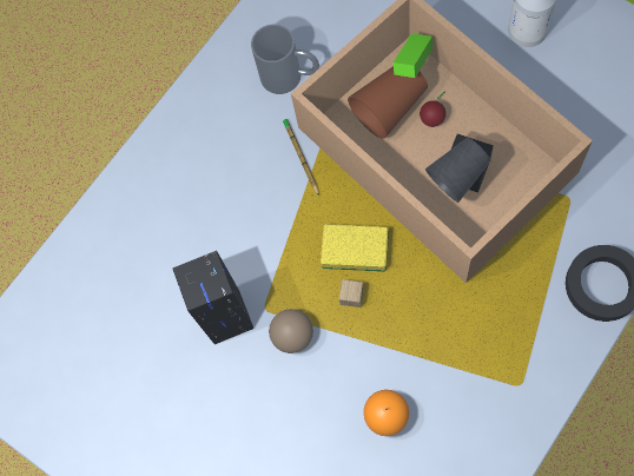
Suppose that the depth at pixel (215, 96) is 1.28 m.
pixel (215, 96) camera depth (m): 1.28
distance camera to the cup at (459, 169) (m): 1.12
